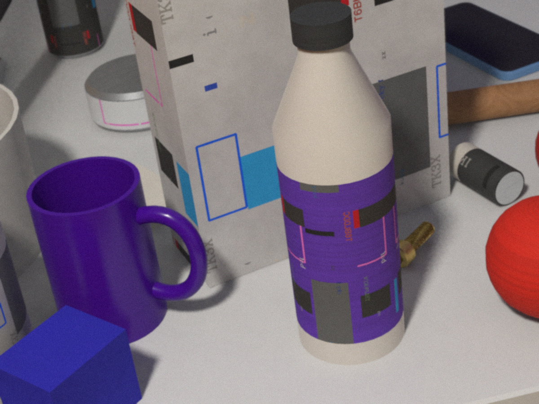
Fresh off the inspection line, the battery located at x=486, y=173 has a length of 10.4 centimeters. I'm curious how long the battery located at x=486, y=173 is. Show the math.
True span ≈ 10.4 cm, as given
There's nothing to calculate: the length is 10.4 cm.
